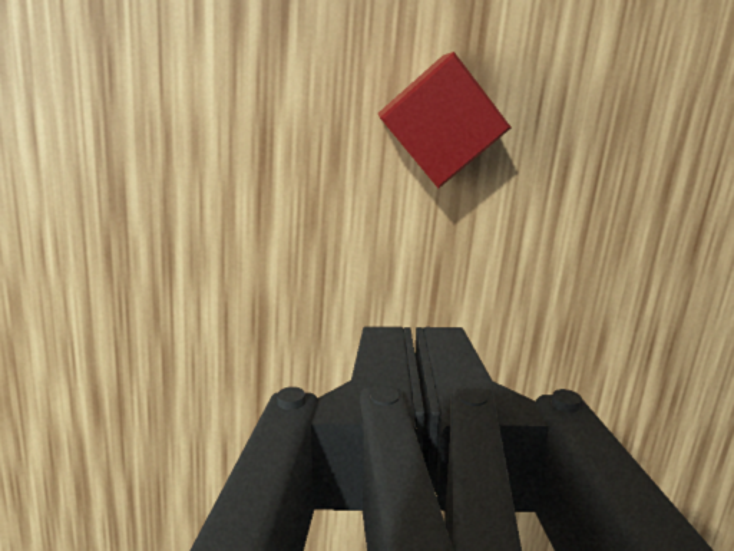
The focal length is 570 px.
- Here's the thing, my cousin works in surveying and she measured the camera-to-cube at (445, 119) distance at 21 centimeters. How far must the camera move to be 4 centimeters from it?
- 17 centimeters
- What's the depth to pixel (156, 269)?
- 26.5 centimeters
